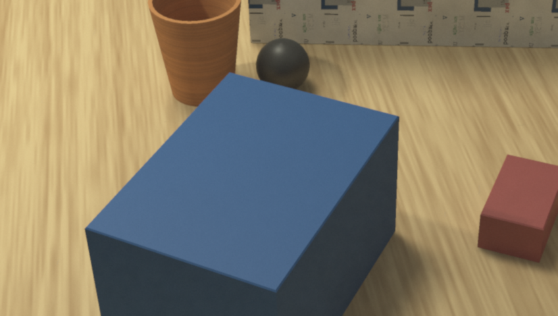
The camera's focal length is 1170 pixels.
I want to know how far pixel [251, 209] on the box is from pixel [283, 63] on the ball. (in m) 0.237 m
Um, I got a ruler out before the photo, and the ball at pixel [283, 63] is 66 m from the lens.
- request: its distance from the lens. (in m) About 0.844 m, going by the photo. Is 66 m a typo?
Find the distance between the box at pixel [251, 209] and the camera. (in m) 0.628 m
